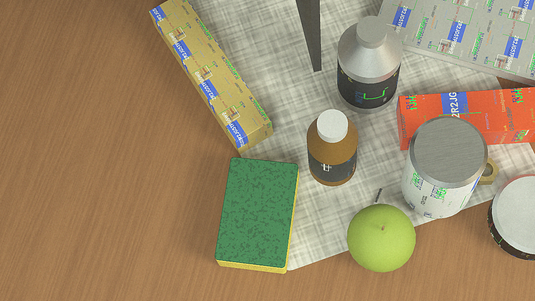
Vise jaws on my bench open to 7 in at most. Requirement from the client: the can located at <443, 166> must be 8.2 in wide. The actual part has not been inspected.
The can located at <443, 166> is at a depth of 30.7 in.
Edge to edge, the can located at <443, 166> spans 2.8 in.
